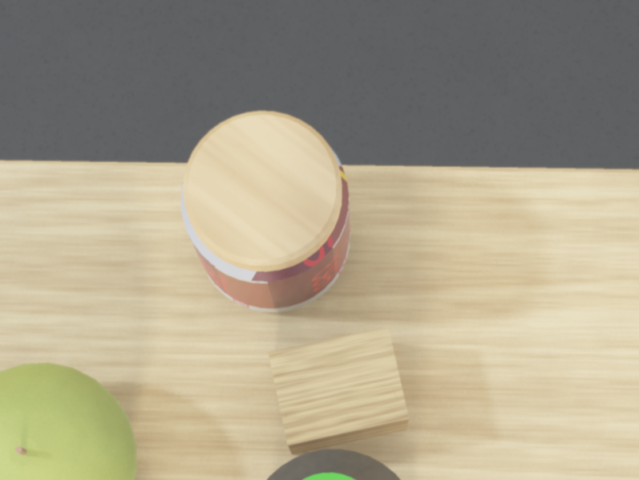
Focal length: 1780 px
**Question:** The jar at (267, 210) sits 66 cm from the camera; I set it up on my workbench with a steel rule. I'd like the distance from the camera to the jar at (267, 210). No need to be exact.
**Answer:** Seen from the camera, the jar at (267, 210) lies at a depth of 66 cm.

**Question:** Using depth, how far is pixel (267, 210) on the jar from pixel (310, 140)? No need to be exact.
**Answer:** The segment joining pixel (267, 210) on the jar and pixel (310, 140) has a length of 3 cm.

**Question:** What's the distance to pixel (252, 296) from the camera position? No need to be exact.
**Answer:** The camera is separated from pixel (252, 296) by 71 cm.

